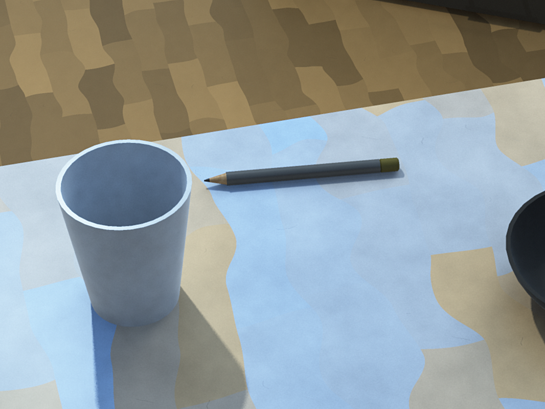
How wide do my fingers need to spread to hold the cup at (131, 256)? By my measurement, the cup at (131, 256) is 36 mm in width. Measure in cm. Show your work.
Real size = 3.6 cm, as given
Answer: 3.6 cm
